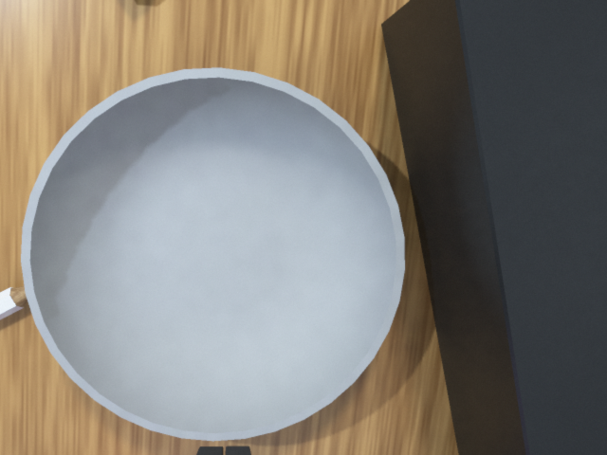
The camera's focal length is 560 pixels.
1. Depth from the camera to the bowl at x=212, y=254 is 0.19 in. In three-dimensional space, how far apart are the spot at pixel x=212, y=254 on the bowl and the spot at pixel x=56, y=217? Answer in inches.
It's about 2.3 in.
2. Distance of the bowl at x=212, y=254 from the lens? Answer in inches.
I think there's been a mix-up: it looks like 8.4 in, not 0.19 in.
